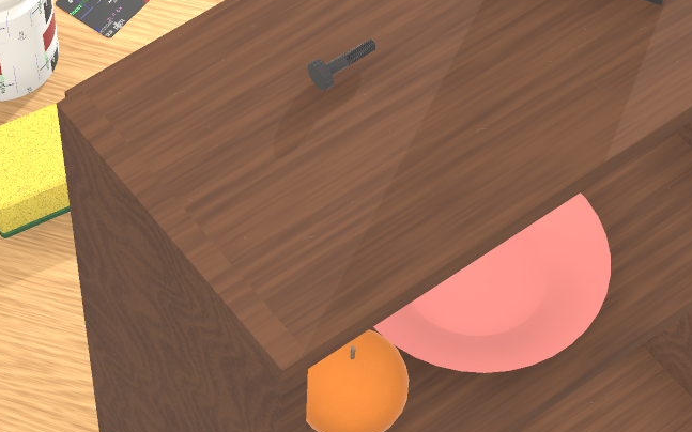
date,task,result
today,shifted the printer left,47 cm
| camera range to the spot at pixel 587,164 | 100 cm. |
